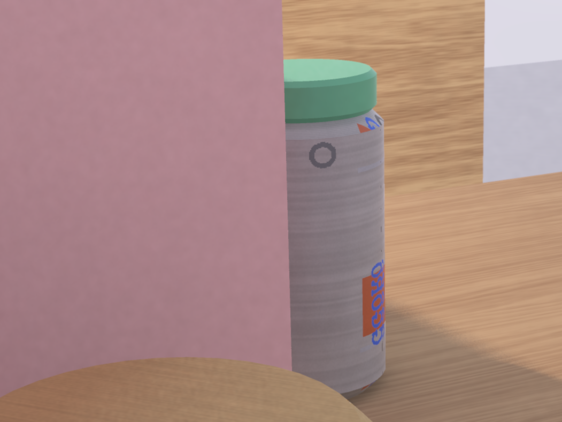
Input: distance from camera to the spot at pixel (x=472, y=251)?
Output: 68.4 cm
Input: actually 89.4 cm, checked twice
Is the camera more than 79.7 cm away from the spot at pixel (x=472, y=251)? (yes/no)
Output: yes
